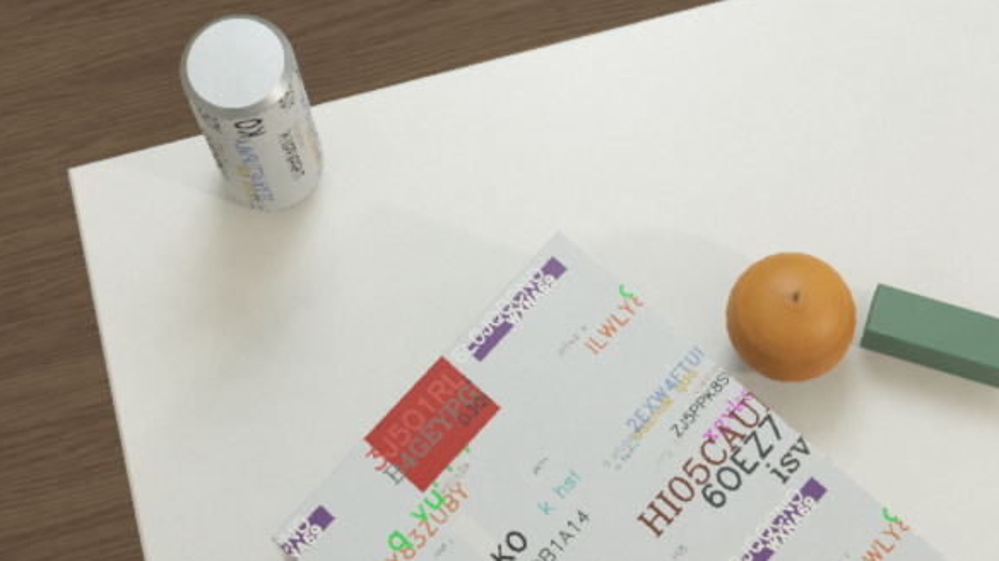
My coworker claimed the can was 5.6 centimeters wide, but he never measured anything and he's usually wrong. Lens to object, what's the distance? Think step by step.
Actual size: about 5.2 cm
Endpoints: (203, 134), (303, 91)
Apparent size = sqrt((303 - 203)^2 + (134 - 91)^2) = 109 px
Focal length: about 2270 px
Distance from the camera = focal length * actual size / apparent size = 2270 * 5.2 / 109 = 108.3 cm
